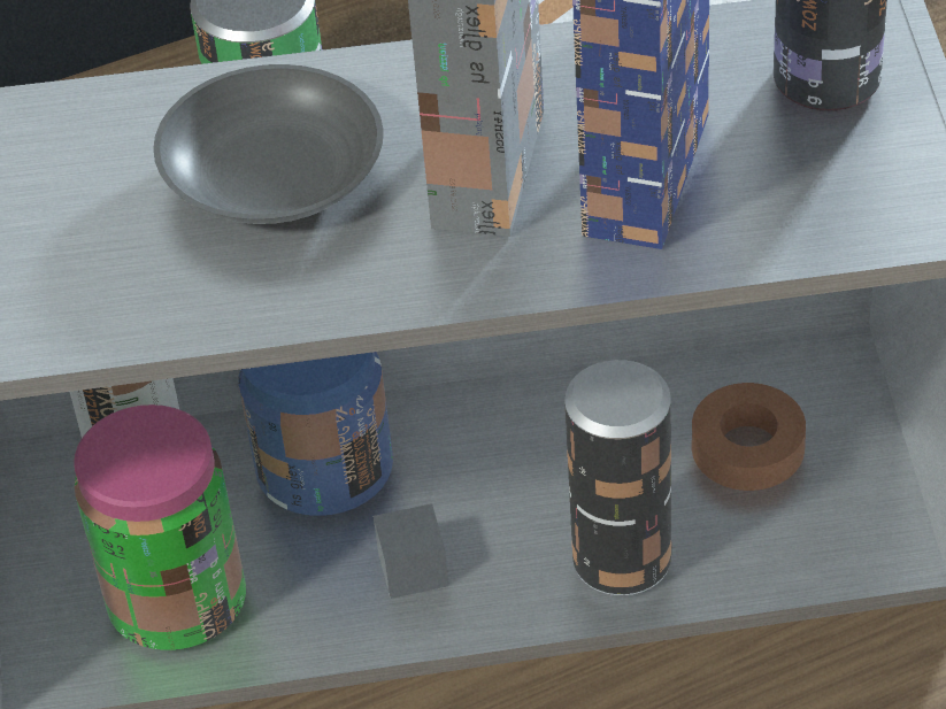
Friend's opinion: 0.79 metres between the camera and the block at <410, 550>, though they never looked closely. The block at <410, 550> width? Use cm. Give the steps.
Depth ~ 138.0 cm
Endpoints: (379, 557), (443, 544)
Span in the image = sqrt((443 - 379)**2 + (557 - 544)**2) = 65 px
Focal length ~ 2630 px
Actual span = depth * span in the image / focal length = 138.0 * 65 / 2630 = 3.4 cm
